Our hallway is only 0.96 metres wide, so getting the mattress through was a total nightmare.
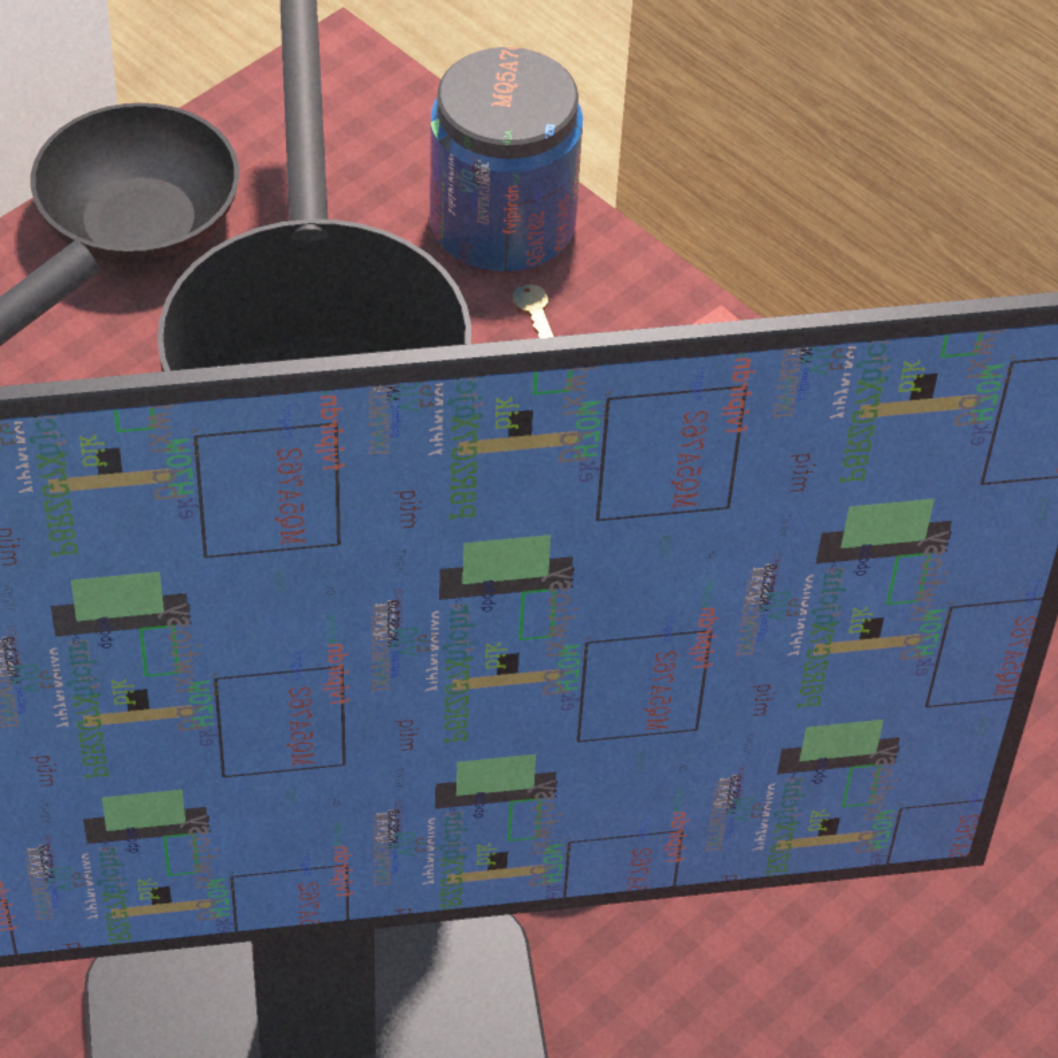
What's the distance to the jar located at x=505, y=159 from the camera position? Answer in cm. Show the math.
Physical span ≈ 8.6 cm
Opposite edges: (430, 156), (579, 161)
Apparent span = sqrt((579 - 430)^2 + (161 - 156)^2) = 149 px
Focal length ≈ 2930 px
Depth = focal length * physical span / apparent span = 2930 * 8.6 / 149 = 169.1 cm
